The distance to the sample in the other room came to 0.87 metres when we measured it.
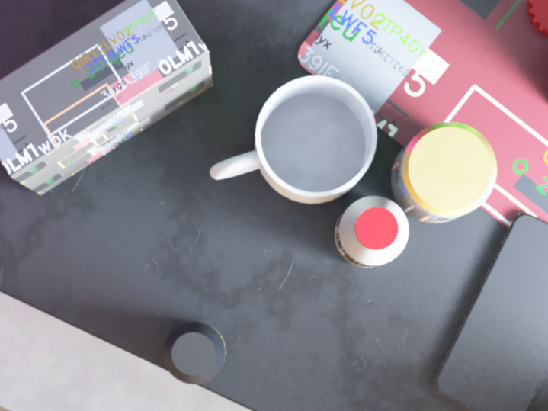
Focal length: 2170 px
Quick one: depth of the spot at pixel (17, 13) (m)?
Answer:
1.63 metres
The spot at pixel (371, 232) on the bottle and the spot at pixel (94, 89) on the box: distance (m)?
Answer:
0.23 metres
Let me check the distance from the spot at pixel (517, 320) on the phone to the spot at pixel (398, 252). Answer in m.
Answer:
0.13 metres
